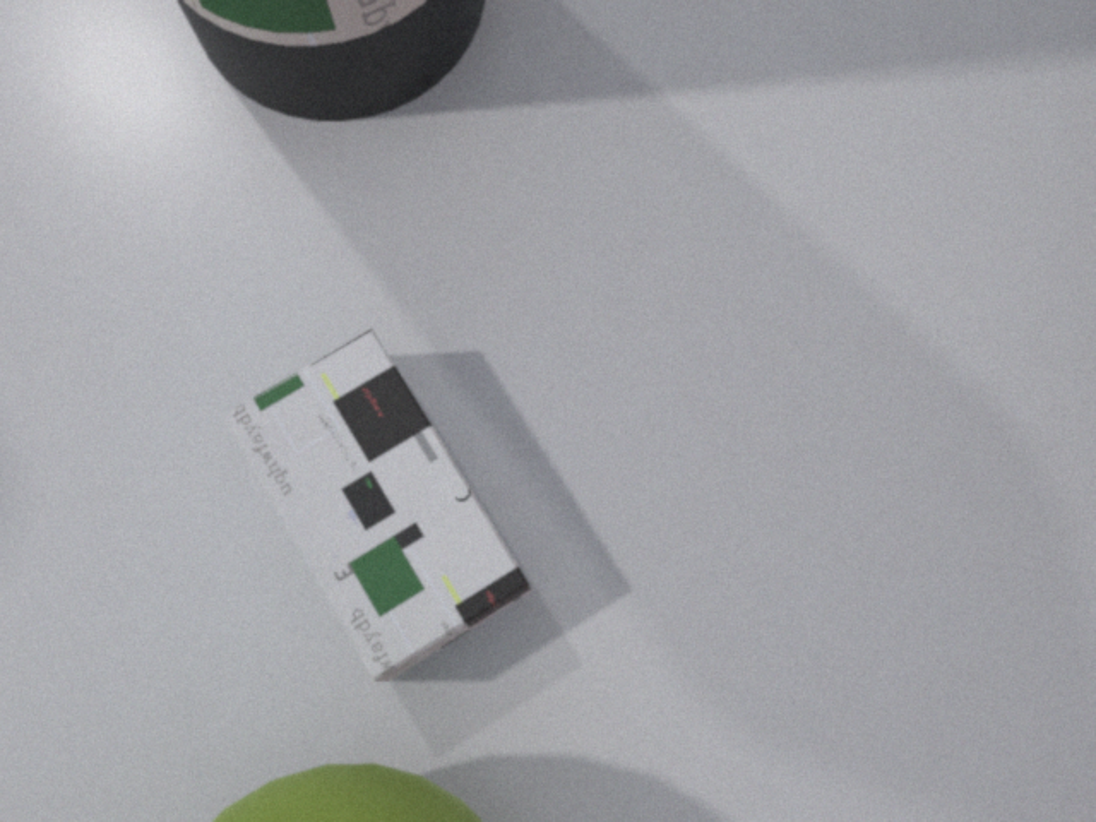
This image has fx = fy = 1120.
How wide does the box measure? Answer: 1.7 in.
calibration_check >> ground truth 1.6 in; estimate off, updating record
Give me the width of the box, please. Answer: 1.6 in.
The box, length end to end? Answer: 2.9 in.
